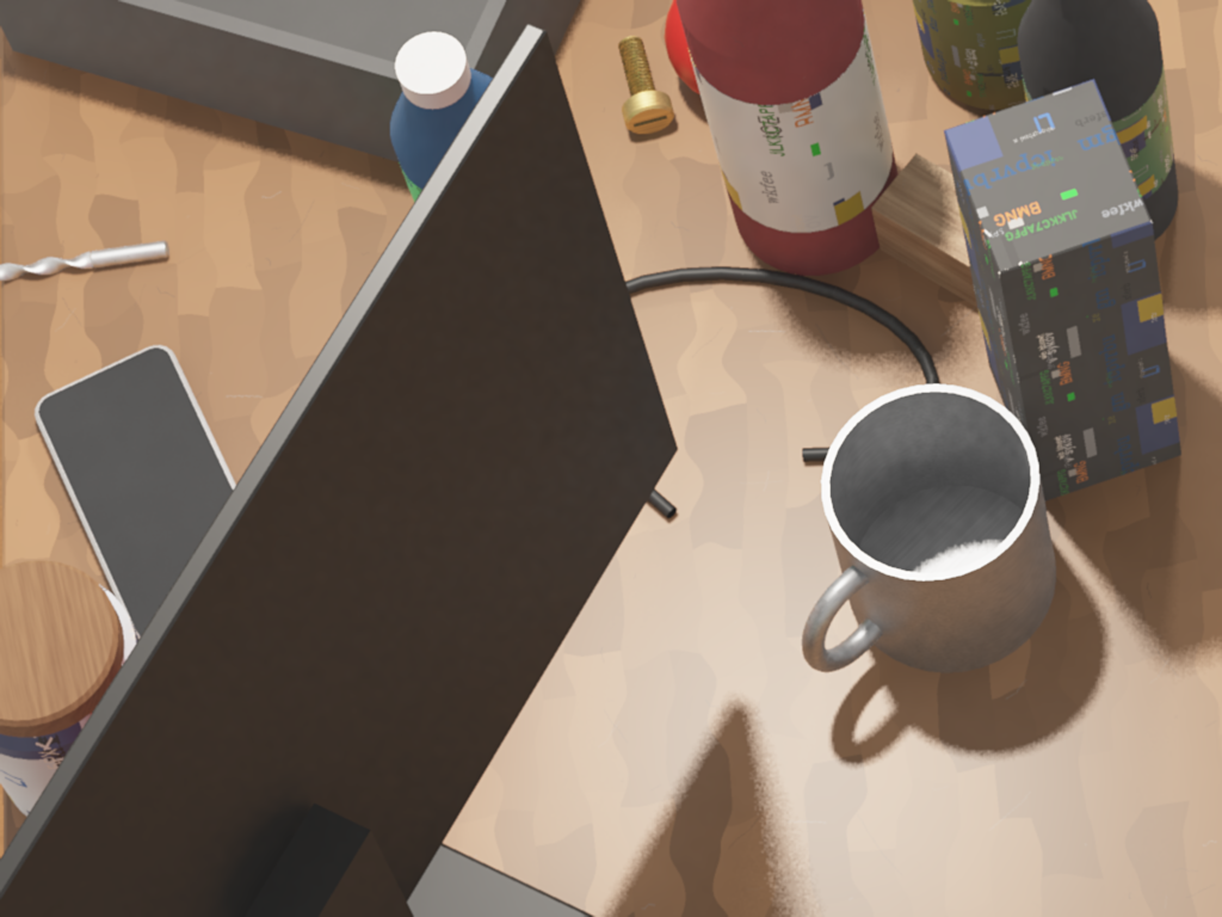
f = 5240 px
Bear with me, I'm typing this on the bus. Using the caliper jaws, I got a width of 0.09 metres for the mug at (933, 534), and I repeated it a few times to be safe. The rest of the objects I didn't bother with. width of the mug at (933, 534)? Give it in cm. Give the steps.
Actual span ≈ 9.0 cm (as stated)
Answer: 9.0 cm
